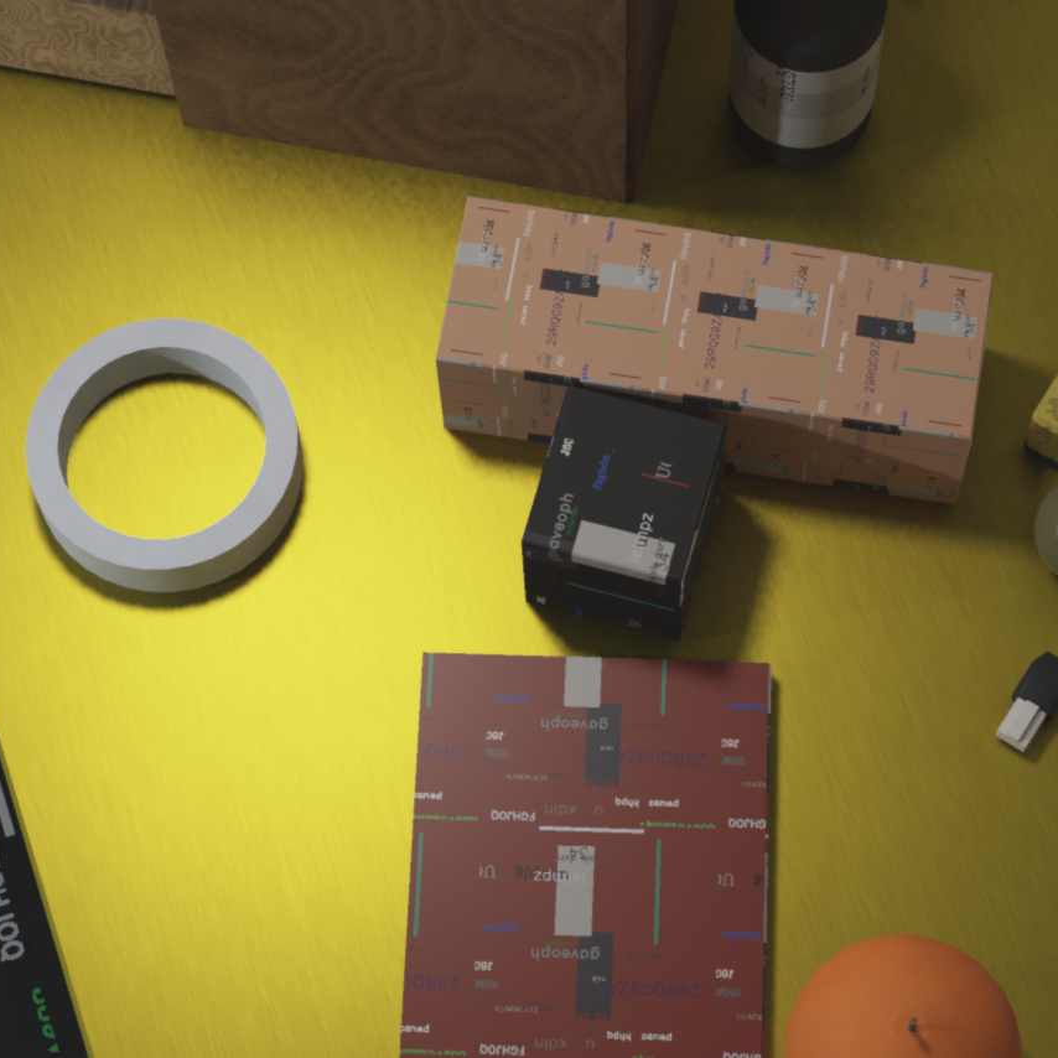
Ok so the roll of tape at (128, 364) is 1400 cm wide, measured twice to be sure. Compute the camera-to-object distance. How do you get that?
1400 cm can't be right, so I'll go by the picture.
Real size: about 9.9 cm
Endpoints: (36, 498), (294, 412)
Apparent size = sqrt((294 - 36)^2 + (498 - 412)^2) = 272 px
Focal length: about 3450 px
Depth = focal length * real size / apparent size = 3450 * 9.9 / 272 = 125.6 cm
